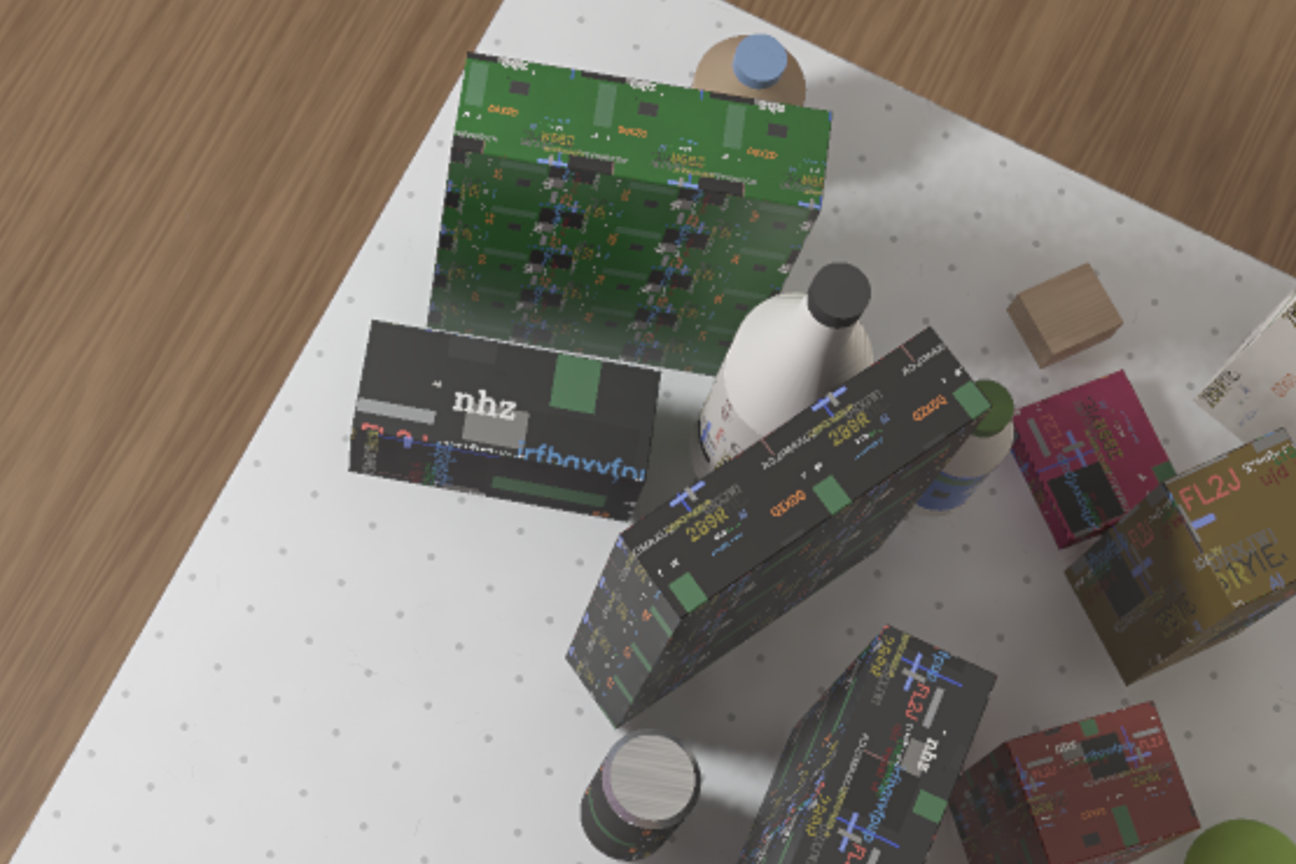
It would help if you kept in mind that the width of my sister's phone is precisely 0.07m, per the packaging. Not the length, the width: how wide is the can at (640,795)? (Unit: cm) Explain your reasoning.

Distance from the camera: about 150.9 cm
Edge pixels: (600, 769), (680, 822)
Span in the image = sqrt((680 - 600)^2 + (822 - 769)^2) = 96 px
Focal length: about 2840 px
Actual span = distance from the camera * span in the image / focal length = 150.9 * 96 / 2840 = 5.1 cm
